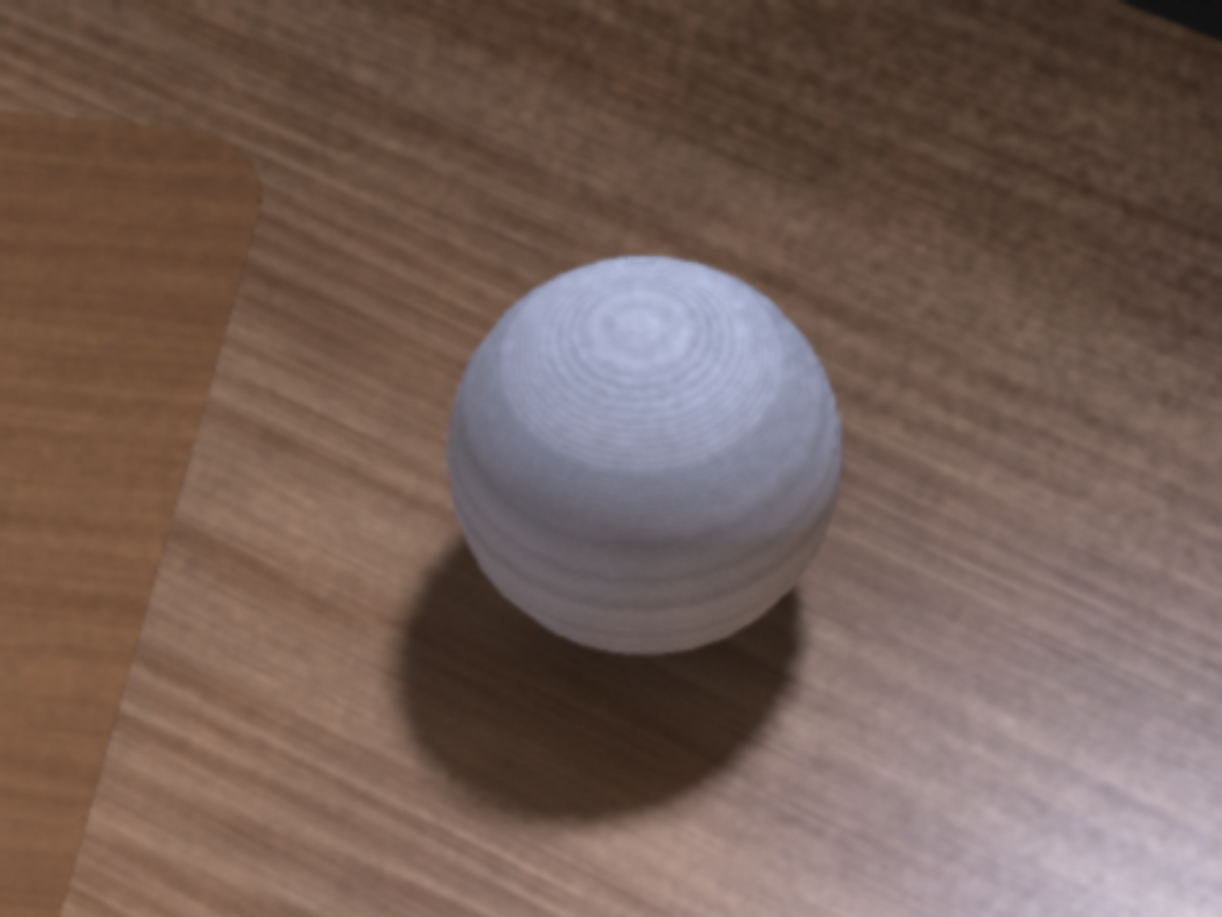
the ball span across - 0.05 m
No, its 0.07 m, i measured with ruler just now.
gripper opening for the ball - 0.07 m
